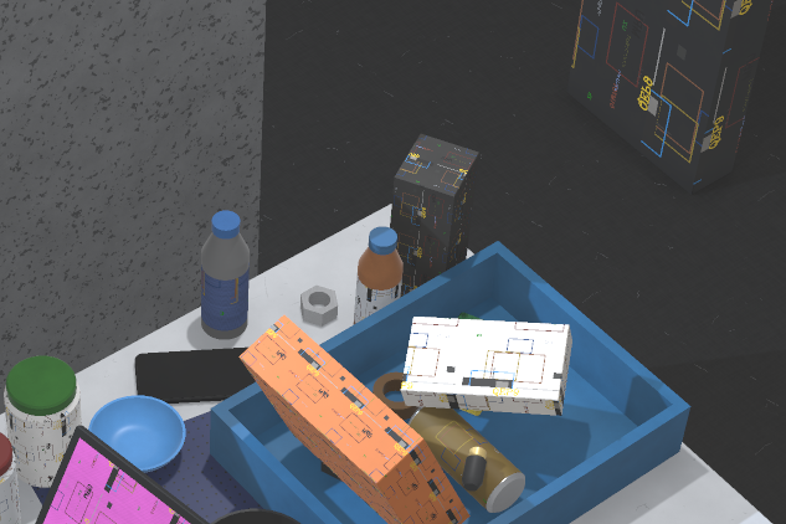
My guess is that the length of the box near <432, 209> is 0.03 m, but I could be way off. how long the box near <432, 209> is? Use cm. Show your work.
Distance from the camera ~ 265.5 cm
Endpoints: (421, 285), (439, 140)
Size in pixels = sqrt((439 - 421)**2 + (285 - 140)**2) = 146 px
Focal length ~ 2440 px
Physical size = distance from the camera * size in pixels / focal length = 265.5 * 146 / 2440 = 15.9 cm
